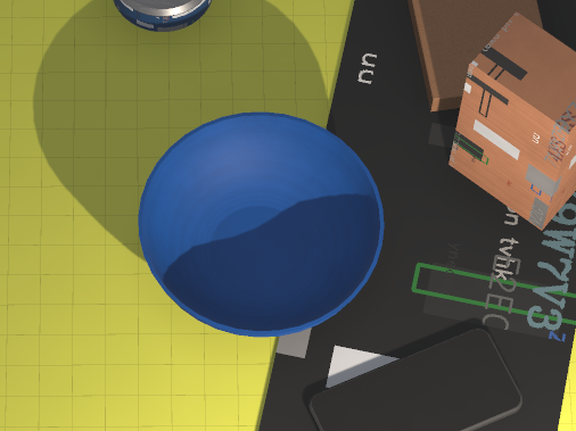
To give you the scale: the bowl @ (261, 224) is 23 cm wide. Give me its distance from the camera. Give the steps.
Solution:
True span ≈ 23.0 cm, as given
Endpoints: (178, 140), (343, 306)
Apparent span = √((343 - 178)² + (306 - 140)²) = 234 px
Focal length ≈ 2890 px
Distance = focal length · true span / apparent span = 2890 · 23.0 / 234 = 284.1 cm
